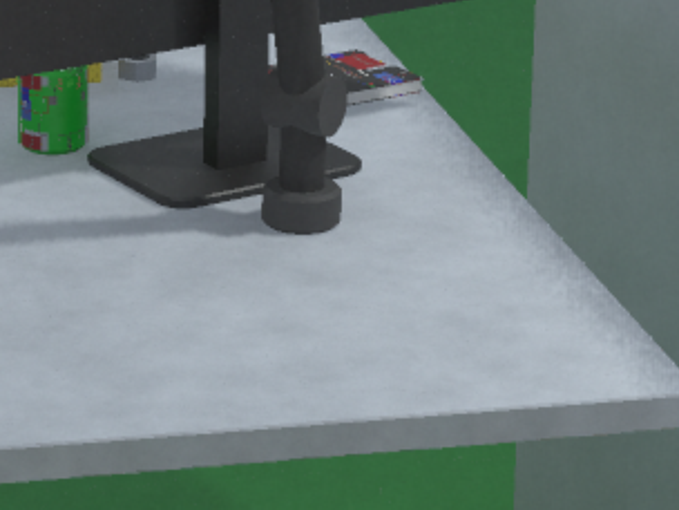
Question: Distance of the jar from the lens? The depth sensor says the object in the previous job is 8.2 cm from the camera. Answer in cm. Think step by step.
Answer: Actual size ~ 6.5 cm
Edges: (18, 109), (88, 109)
Apparent size = 88 - 18 = 70 px
Focal length ~ 3050 px
Distance = focal length * actual size / apparent size = 3050 * 6.5 / 70 = 283.2 cm
